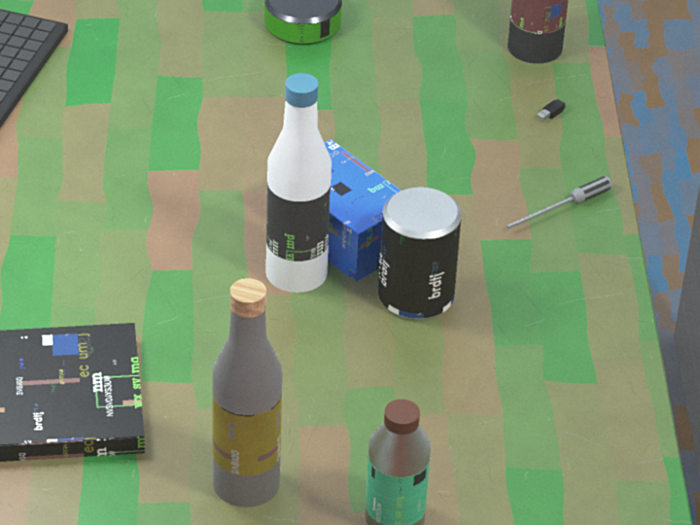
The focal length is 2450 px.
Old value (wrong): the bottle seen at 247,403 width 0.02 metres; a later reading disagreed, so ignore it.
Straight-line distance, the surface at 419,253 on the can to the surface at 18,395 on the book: 0.4 metres.
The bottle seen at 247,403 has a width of 0.06 metres.
